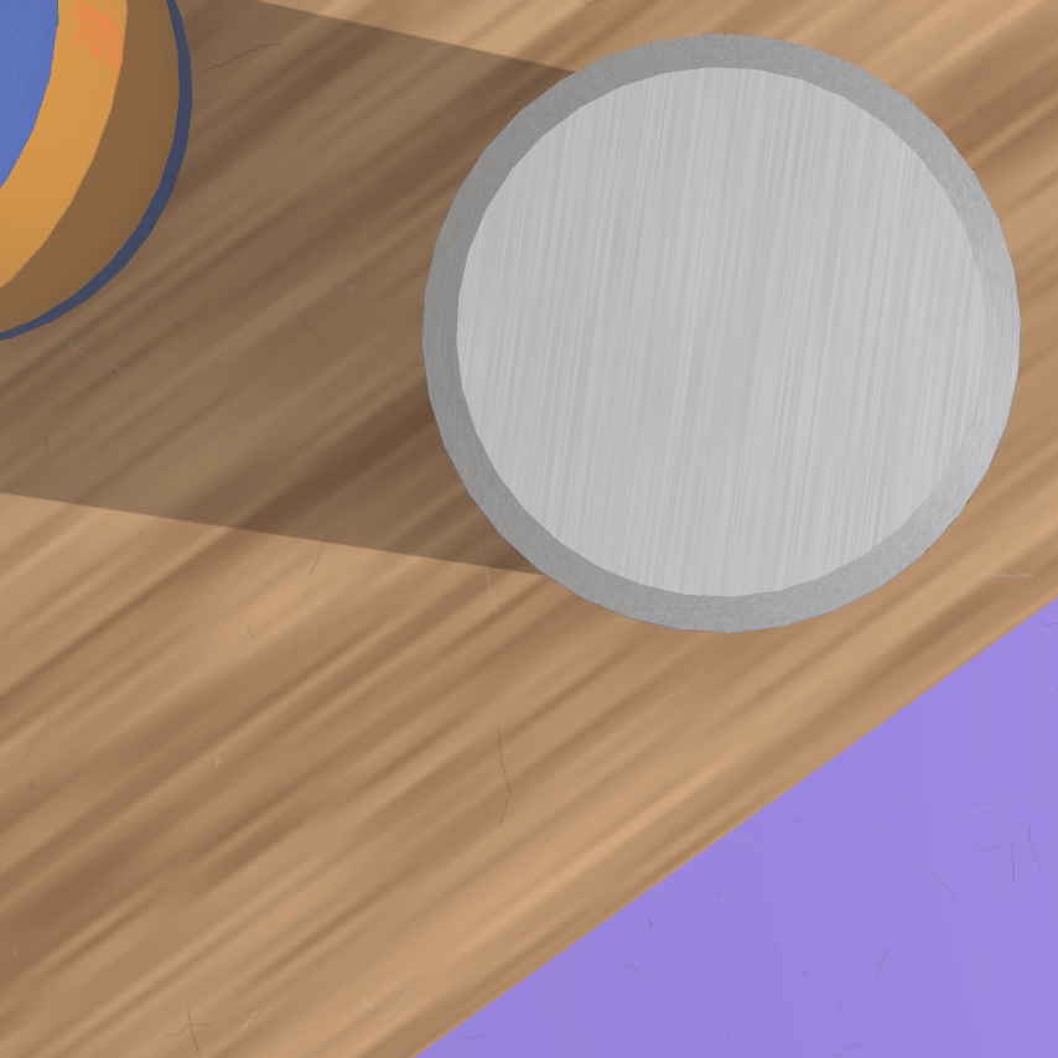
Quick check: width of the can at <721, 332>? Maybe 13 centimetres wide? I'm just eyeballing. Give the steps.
Distance from the camera ≈ 52.1 cm
Edges: (454, 466), (987, 199)
Apparent size = √((987 - 454)² + (466 - 199)²) = 596 px
Focal length ≈ 4740 px
Actual size = distance from the camera · apparent size / focal length = 52.1 · 596 / 4740 = 6.6 cm
